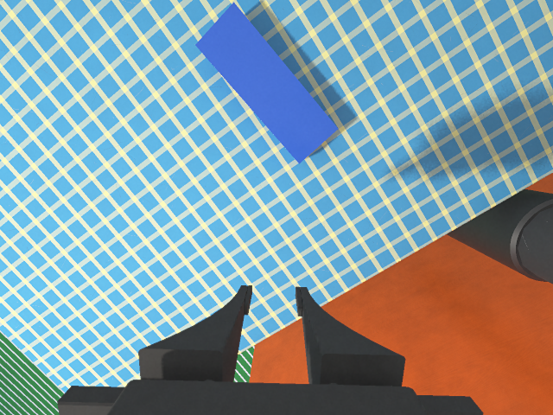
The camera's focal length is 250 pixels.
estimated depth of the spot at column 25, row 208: 11 inches
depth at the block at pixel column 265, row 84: 9 inches
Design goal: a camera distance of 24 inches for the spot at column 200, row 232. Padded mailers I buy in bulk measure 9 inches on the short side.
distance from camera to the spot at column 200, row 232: 11 inches
